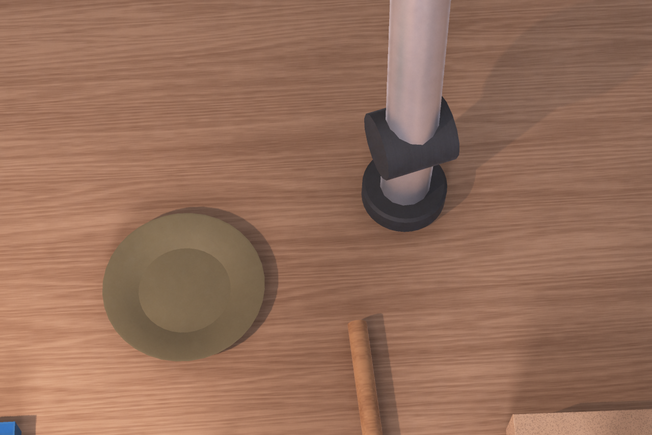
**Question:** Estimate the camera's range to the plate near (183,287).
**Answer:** approximately 1.69 m

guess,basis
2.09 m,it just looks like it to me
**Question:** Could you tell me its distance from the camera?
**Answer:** approximately 1.69 m

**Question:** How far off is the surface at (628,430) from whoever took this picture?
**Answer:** approximately 1.55 m

